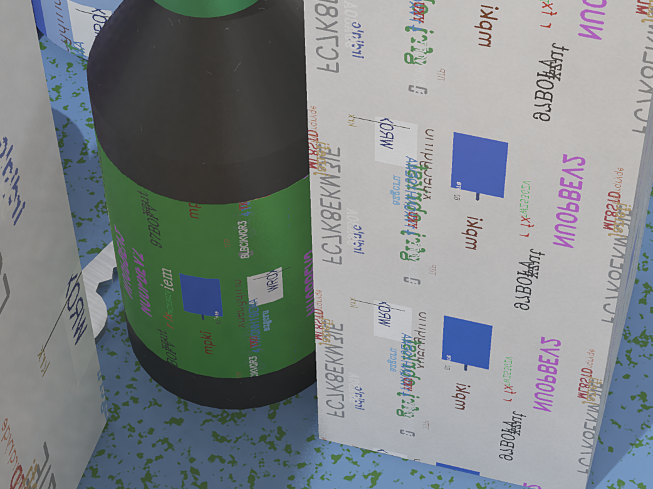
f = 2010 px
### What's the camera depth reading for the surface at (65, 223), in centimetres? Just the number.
45.5

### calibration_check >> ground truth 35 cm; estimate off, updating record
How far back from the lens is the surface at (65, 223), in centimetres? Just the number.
35

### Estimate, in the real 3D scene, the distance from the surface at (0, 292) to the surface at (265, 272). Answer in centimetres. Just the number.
6

